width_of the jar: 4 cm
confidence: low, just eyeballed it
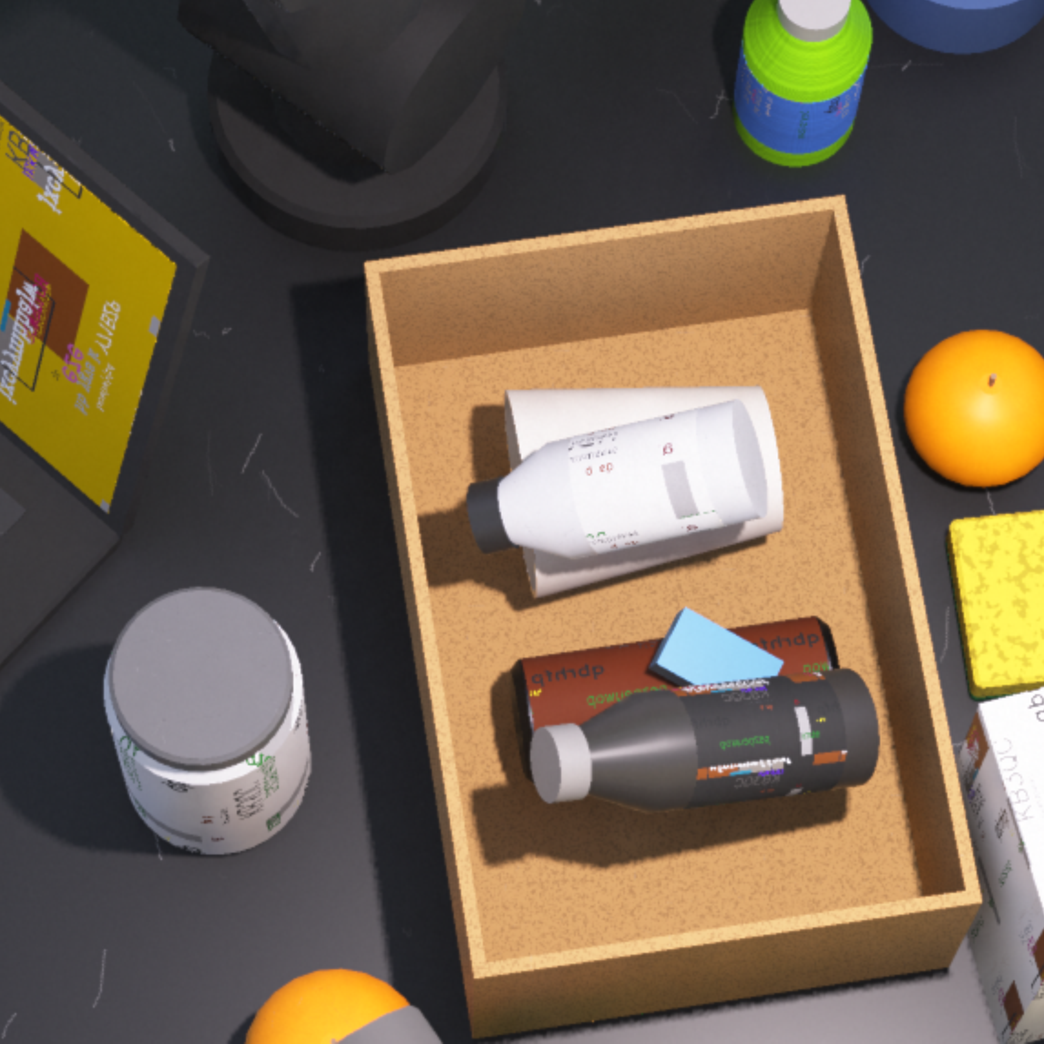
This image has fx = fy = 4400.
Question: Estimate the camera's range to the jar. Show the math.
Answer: Physical size ≈ 7.6 cm
Edge pixels: (113, 734), (304, 707)
Size in the image = √((304 − 113)² + (734 − 707)²) = 193 px
Distance = focal length × physical size ÷ size in the image = 4400 × 7.6 ÷ 193 = 173.3 cm
